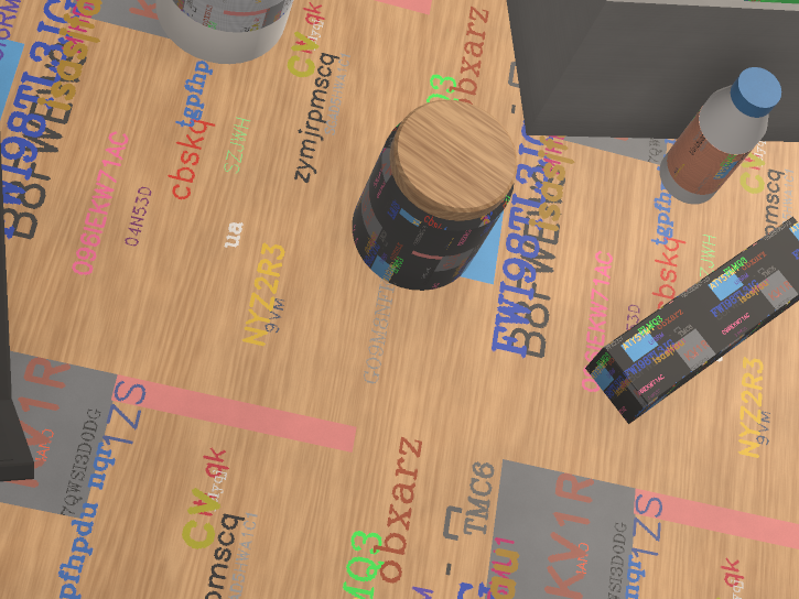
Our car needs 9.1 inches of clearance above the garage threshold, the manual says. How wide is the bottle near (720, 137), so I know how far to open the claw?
The bottle near (720, 137) measures 1.7 inches across.
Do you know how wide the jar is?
The span of the jar from edge to edge is 3.1 inches.
